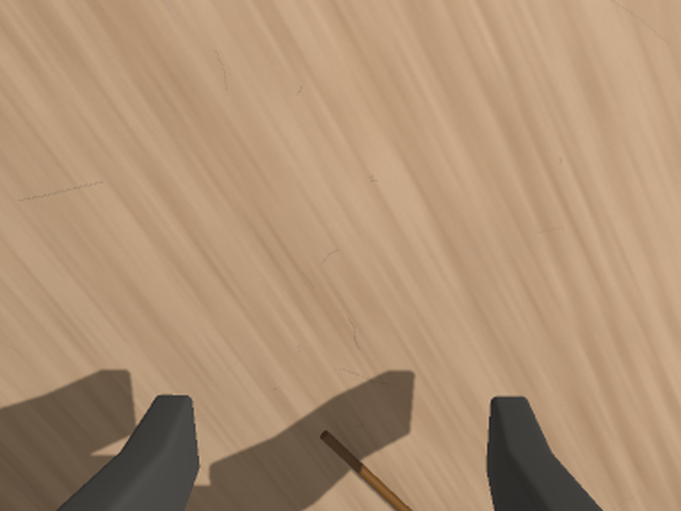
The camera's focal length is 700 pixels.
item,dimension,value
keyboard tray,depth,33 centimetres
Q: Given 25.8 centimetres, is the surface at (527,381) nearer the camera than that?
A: yes
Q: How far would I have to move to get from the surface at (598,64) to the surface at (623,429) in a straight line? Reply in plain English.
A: About 11.4 centimetres.
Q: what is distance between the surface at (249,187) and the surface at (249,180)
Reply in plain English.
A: That's roughly 0.2 centimetres.
